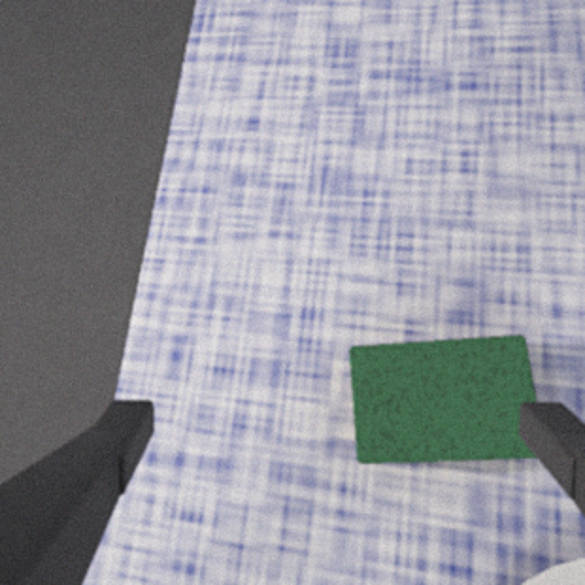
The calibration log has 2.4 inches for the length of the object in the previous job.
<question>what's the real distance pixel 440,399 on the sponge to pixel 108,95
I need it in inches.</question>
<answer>47.3 inches</answer>
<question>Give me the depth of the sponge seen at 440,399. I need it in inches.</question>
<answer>12.7 inches</answer>
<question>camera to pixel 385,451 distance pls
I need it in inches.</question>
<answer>12.7 inches</answer>
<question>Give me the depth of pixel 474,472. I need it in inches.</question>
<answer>13.7 inches</answer>
